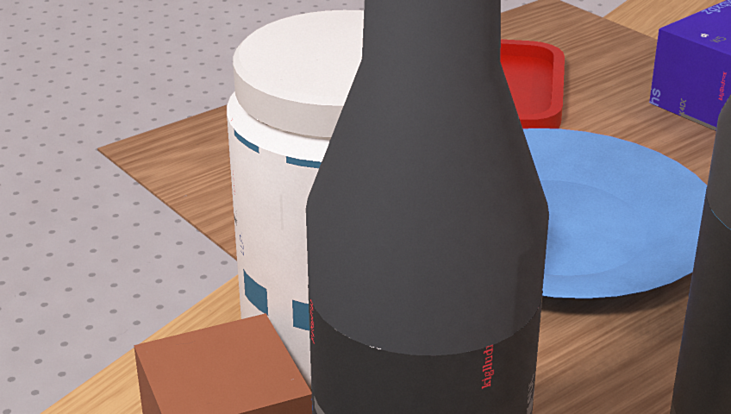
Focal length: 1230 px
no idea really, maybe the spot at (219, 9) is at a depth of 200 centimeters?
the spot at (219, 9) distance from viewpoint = 250.9 centimeters
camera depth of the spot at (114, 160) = 60.2 centimeters
